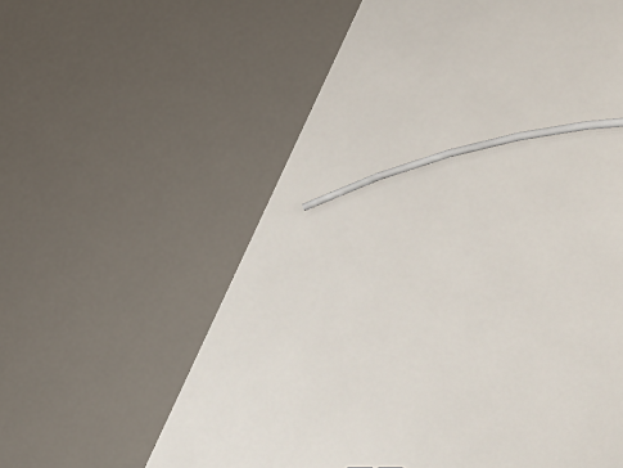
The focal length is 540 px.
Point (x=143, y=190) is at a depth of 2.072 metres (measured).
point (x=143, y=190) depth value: 2.072 metres.
